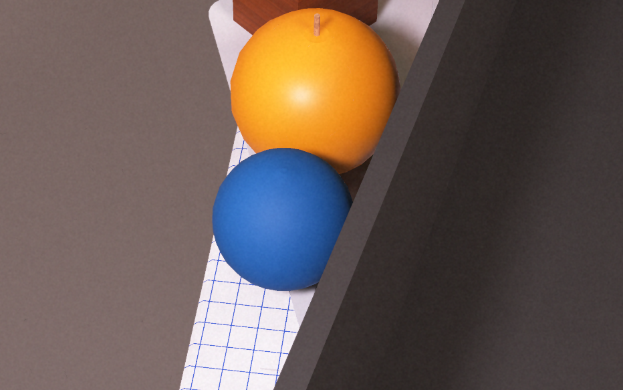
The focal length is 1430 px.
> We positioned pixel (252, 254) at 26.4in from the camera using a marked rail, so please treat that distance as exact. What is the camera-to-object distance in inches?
26.4in
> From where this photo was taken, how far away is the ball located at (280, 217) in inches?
26.1in
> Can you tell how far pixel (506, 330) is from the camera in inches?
27.4in
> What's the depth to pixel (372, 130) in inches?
28.4in
